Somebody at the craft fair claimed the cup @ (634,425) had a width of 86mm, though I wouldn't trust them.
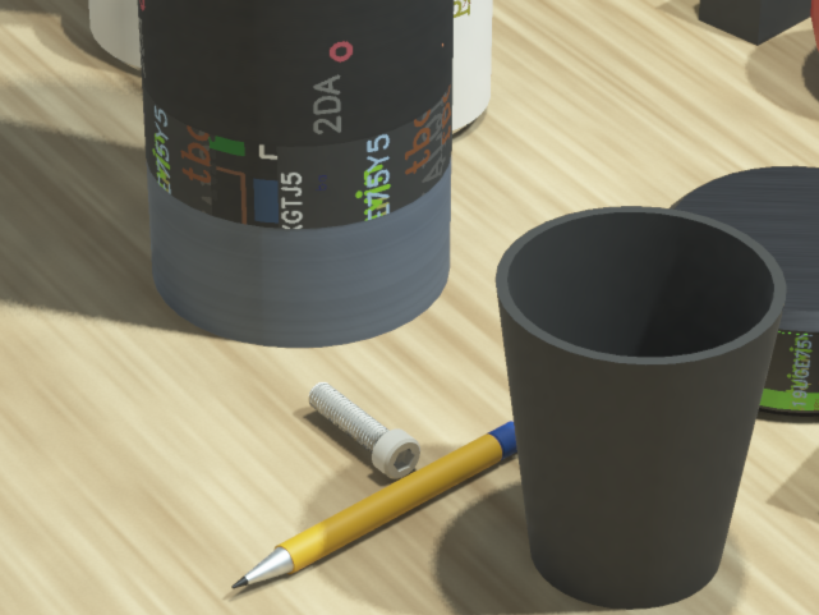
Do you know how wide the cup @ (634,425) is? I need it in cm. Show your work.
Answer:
Depth ≈ 78.0 cm
Opposite edges: (514, 422), (761, 390)
Apparent span = √((761 - 514)² + (422 - 390)²) = 249 px
Focal length ≈ 3160 px
Real span = depth × apparent span / focal length = 78.0 × 249 / 3160 = 6.1 cm
